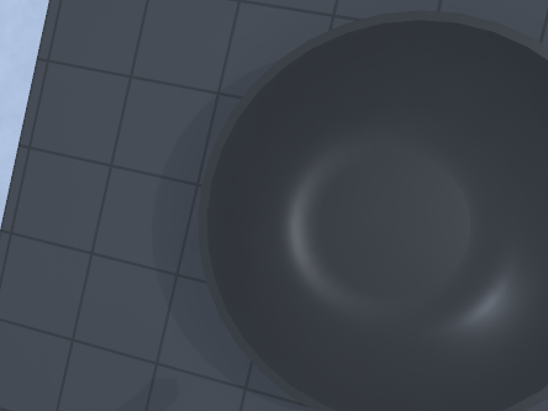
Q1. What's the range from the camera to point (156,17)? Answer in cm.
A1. approximately 25.3 cm

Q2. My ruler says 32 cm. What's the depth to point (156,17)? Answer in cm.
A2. 32 cm

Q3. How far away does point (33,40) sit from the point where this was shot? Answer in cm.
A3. approximately 125.9 cm

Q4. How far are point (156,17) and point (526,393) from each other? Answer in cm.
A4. approximately 23.8 cm

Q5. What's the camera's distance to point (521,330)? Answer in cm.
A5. approximately 27.9 cm

